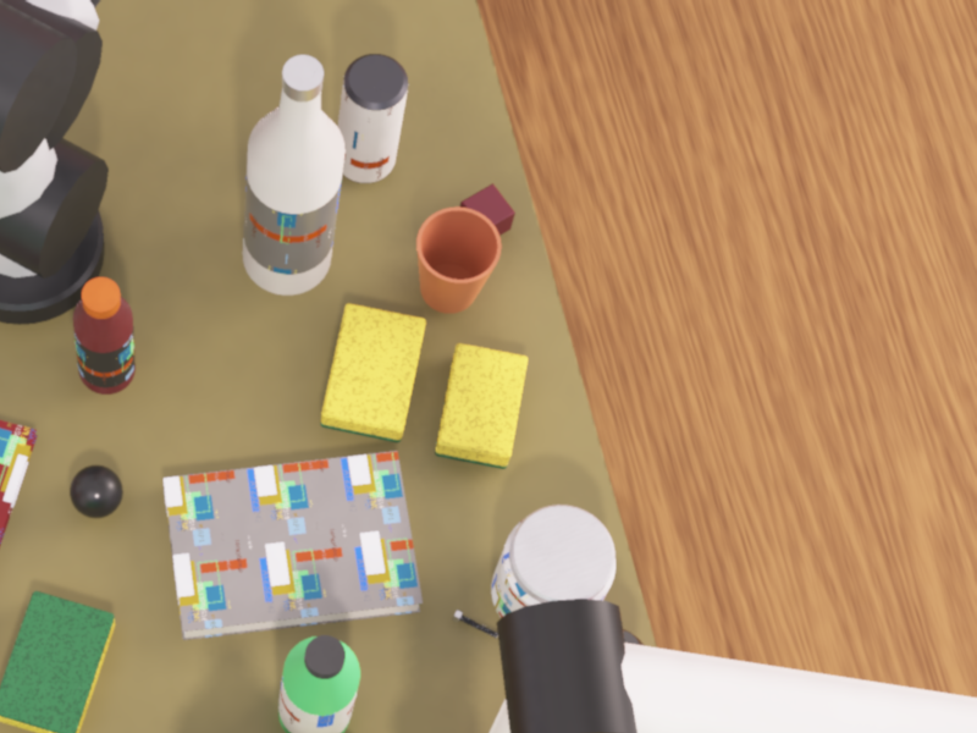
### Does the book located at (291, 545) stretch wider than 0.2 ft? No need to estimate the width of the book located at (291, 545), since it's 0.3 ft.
Yes

